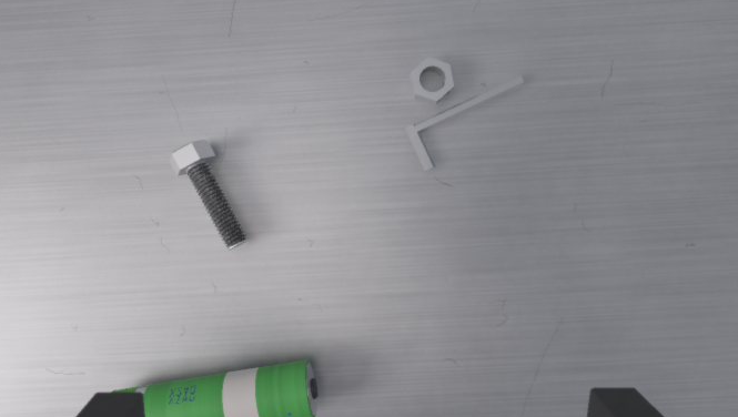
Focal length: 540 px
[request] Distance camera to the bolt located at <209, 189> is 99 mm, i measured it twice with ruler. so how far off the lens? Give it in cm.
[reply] 9.9 centimeters
